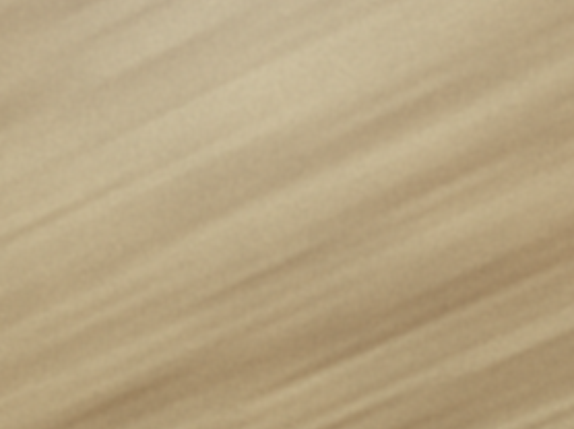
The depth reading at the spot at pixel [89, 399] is 146 mm.
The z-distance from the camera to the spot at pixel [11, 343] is 144 mm.
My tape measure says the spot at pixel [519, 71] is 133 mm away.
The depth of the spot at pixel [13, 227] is 132 mm.
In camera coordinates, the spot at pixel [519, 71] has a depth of 133 mm.
